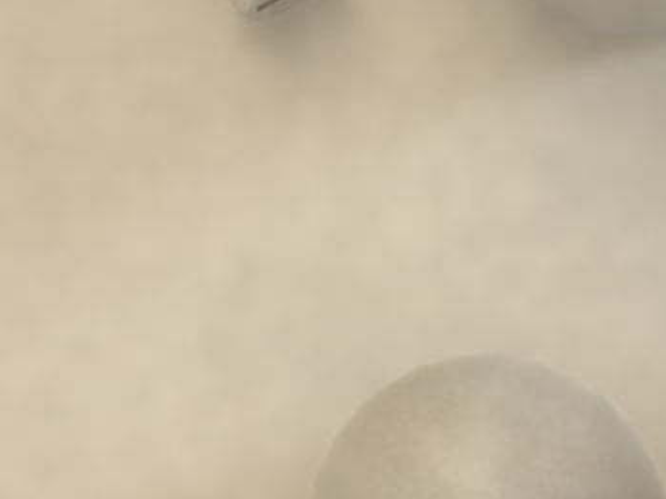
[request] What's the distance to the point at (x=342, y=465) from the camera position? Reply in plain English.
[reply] Along the camera's viewing axis, the point at (x=342, y=465) is 978 mm out.
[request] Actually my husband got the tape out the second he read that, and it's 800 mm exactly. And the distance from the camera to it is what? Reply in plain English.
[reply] The camera is separated from the point at (x=342, y=465) by 800 mm.
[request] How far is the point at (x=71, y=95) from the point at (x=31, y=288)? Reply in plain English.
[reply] The 3D distance between the point at (x=71, y=95) and the point at (x=31, y=288) comes to 27 mm.
